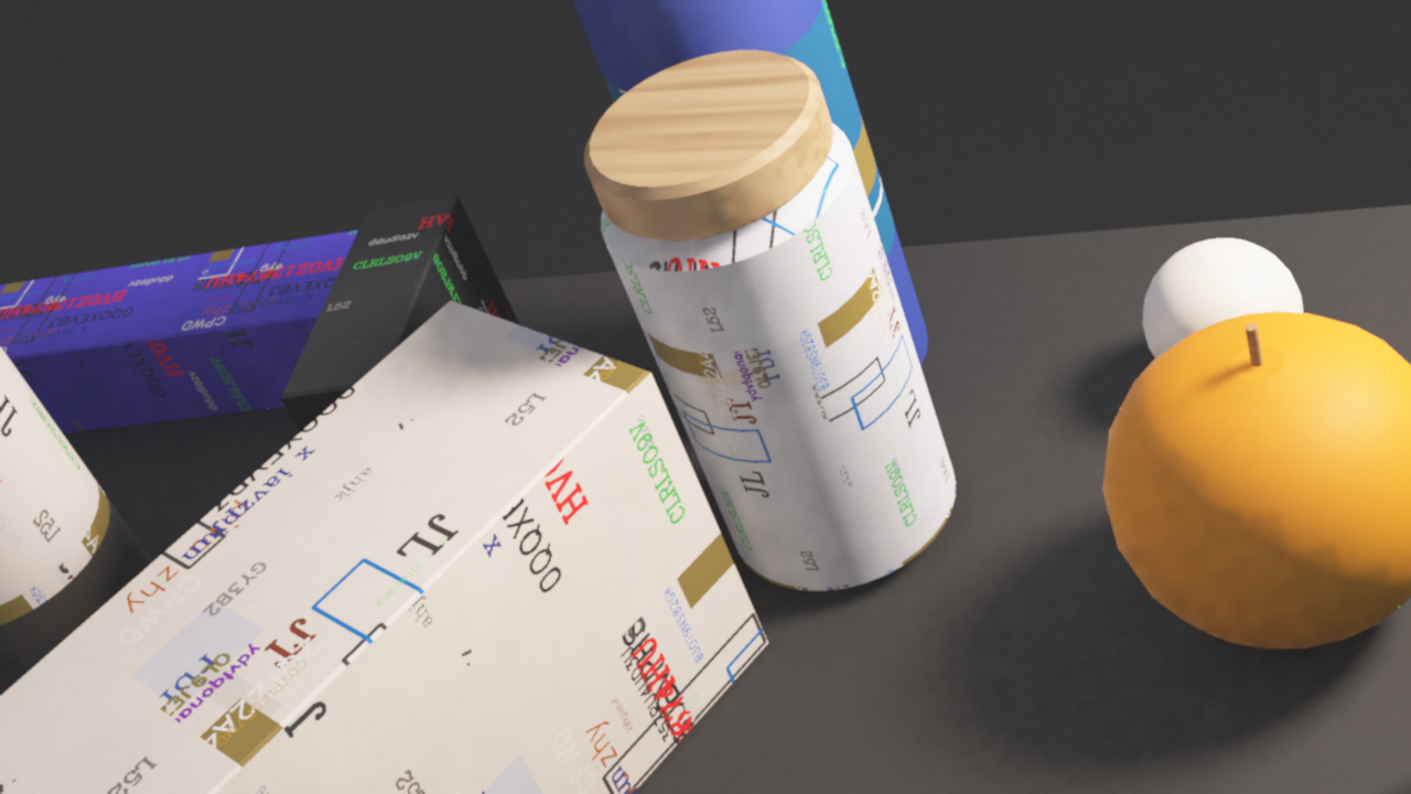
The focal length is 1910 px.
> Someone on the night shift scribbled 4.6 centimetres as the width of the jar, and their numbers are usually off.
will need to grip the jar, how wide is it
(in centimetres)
5.8
